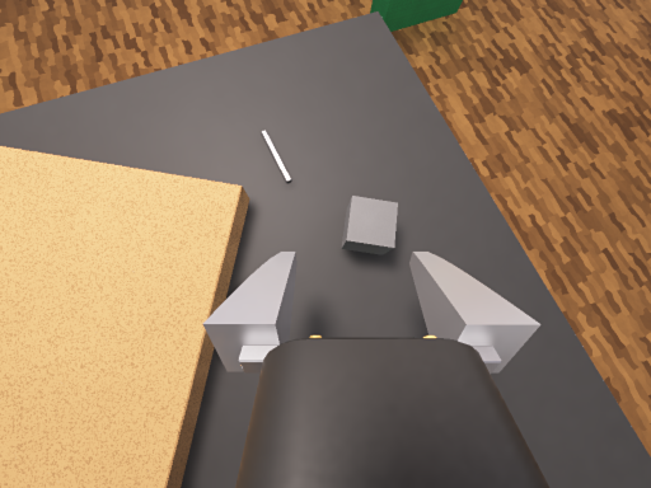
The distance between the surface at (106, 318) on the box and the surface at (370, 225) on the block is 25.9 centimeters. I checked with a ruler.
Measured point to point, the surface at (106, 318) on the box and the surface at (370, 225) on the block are 25.9 centimeters apart.
